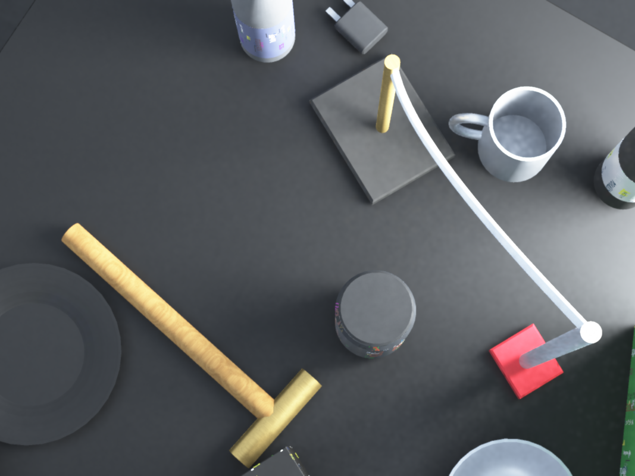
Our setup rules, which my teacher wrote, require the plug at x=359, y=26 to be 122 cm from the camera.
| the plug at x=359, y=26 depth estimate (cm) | 132 |
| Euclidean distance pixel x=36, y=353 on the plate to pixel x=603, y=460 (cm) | 59 |
